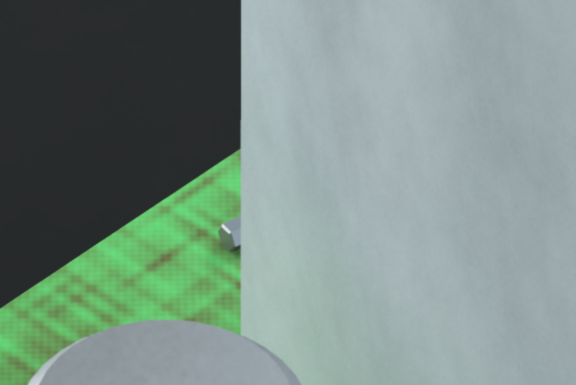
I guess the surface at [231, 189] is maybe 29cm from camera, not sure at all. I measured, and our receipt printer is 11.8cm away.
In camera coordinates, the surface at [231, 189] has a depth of 113.9cm.
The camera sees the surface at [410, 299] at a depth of 88.7cm.
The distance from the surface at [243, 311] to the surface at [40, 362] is 7.9cm.
